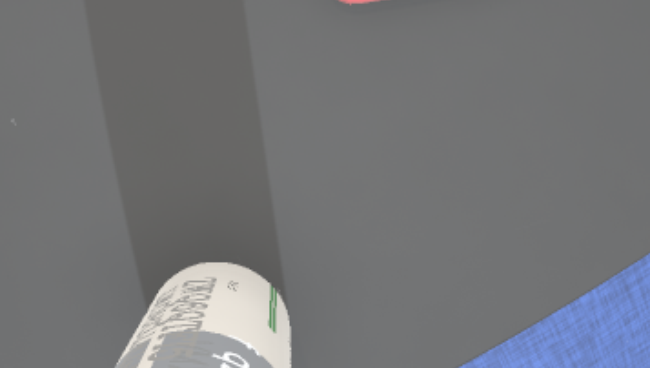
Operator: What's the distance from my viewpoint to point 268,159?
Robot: 23.2 cm
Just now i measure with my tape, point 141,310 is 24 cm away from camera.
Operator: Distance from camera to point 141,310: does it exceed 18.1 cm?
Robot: yes
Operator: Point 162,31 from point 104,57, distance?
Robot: 2.4 cm
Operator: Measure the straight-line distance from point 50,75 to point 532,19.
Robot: 18.2 cm
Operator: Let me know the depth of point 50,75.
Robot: 22.5 cm
